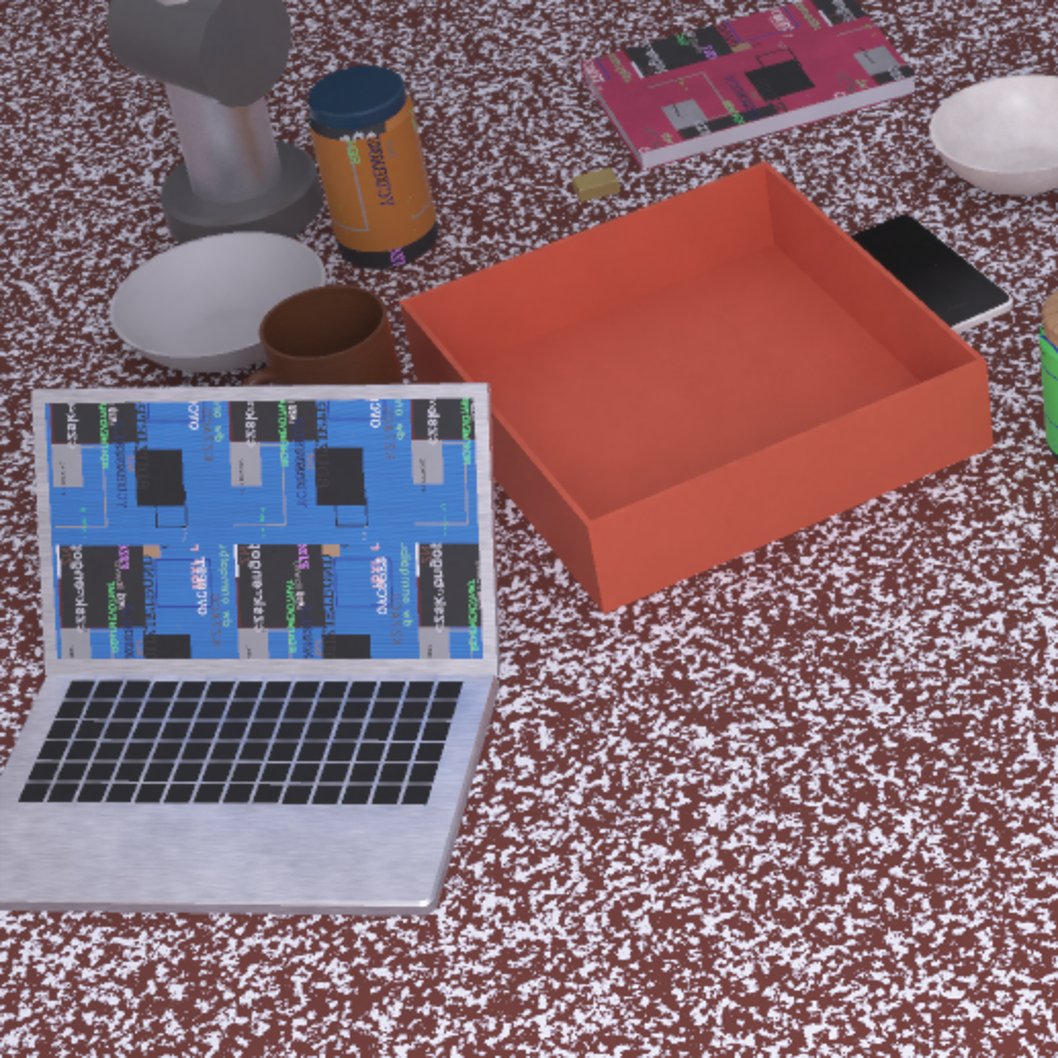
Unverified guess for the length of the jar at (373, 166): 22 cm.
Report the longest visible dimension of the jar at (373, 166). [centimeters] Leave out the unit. 15
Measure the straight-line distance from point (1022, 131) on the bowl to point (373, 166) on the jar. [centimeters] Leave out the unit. 51
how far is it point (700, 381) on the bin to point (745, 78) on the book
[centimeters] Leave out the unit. 40
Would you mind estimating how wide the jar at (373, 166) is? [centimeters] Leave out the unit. 8
